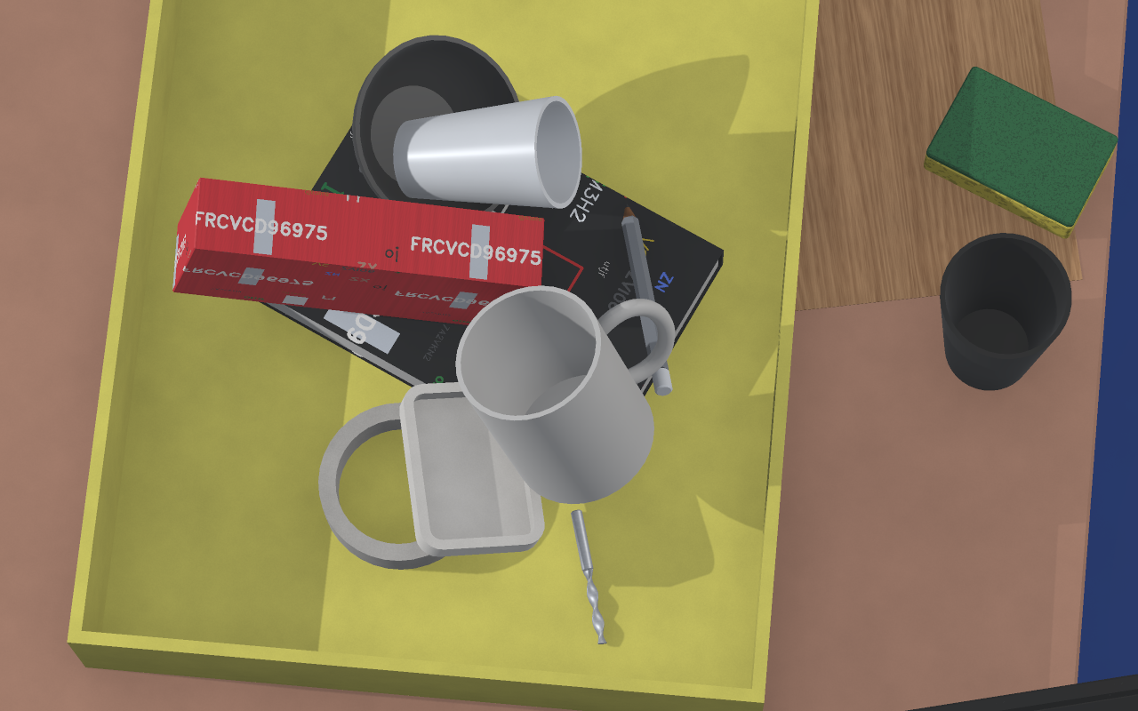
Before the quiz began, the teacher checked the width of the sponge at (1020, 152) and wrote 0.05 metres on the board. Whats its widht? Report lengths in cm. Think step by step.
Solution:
Actual span ~ 5.0 cm (from the question)
There's nothing to calculate: the width is 5.0 cm.
